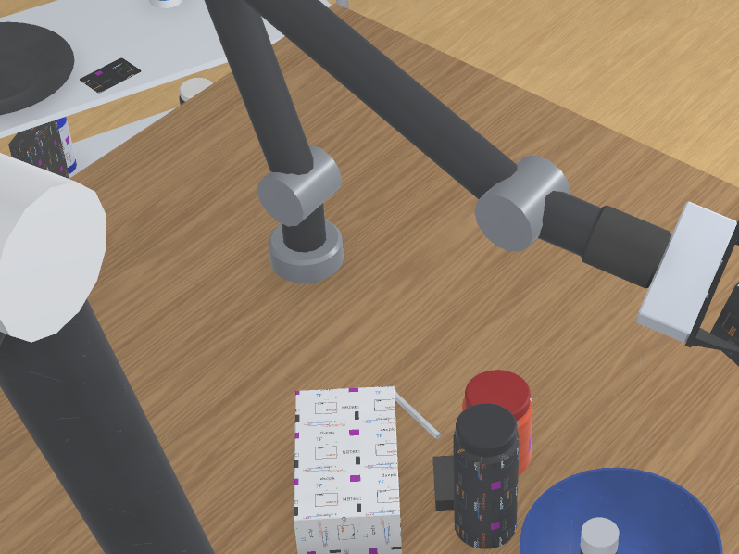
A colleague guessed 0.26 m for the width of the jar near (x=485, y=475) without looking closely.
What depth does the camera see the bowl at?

1.54 m

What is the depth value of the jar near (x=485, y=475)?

1.45 m

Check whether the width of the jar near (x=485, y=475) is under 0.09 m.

yes

